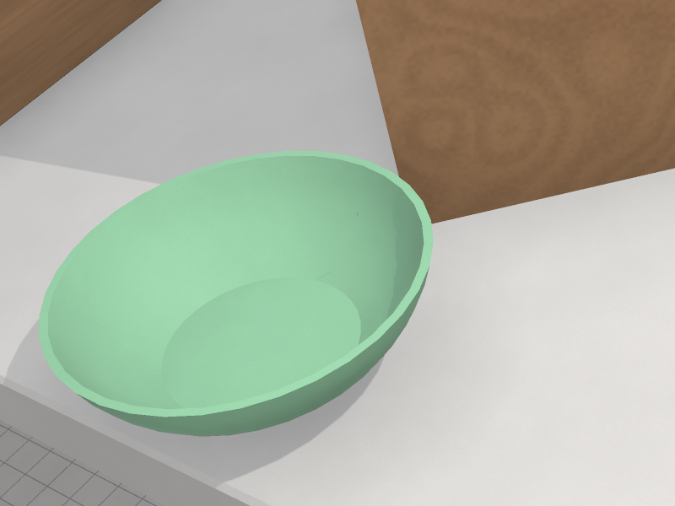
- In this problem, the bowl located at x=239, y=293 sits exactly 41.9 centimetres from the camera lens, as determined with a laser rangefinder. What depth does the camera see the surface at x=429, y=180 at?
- 42 centimetres
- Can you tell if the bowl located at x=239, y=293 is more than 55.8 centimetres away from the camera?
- no
